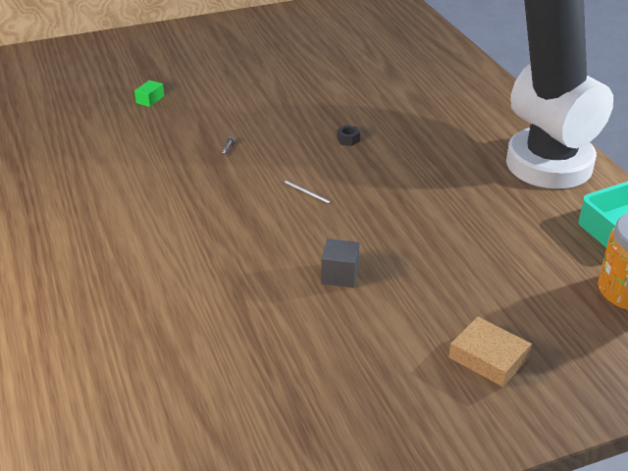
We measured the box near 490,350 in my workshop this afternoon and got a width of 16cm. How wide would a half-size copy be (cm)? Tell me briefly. It works out to 8cm.
